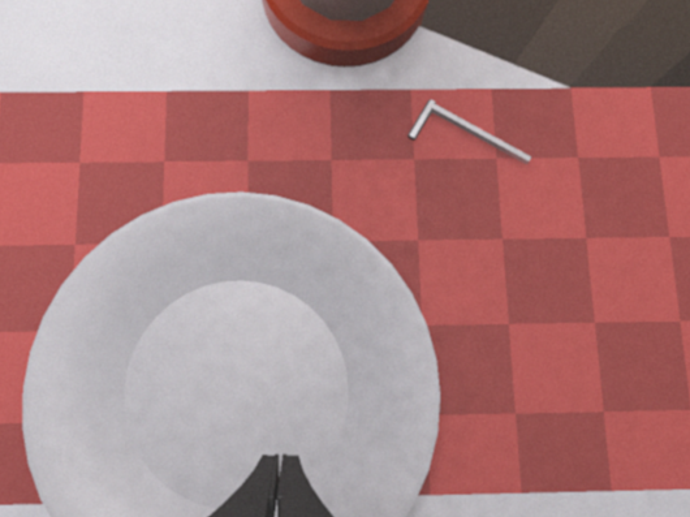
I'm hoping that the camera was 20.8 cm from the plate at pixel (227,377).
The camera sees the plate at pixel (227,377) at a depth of 28.5 cm.
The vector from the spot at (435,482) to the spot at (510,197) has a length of 14.4 cm.
